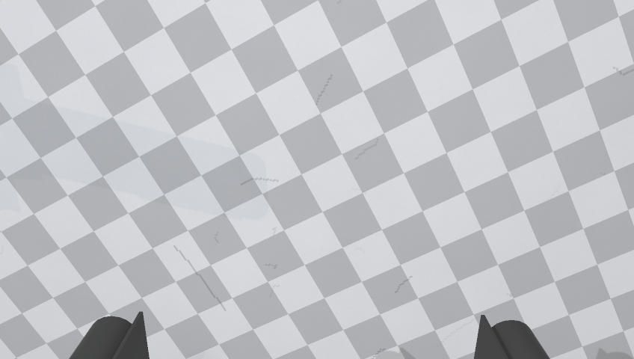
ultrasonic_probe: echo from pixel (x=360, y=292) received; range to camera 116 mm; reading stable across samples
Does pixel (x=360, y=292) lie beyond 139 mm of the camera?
no
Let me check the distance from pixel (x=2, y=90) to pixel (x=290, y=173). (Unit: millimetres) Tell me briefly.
66 mm
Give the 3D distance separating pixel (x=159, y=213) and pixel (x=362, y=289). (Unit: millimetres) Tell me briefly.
Straight line: 53 mm.
